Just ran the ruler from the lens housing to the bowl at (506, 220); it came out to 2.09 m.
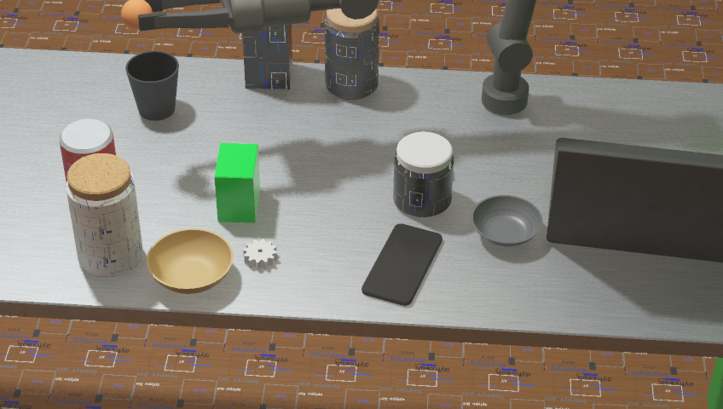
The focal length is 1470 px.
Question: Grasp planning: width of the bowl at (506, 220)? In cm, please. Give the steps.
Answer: Depth ~ 209.0 cm (from the question)
Opposite edges: (471, 221), (541, 221)
Apparent size = 541 - 471 = 70 px
Physical size = depth * apparent size / focal length = 209.0 * 70 / 1470 = 10.0 cm
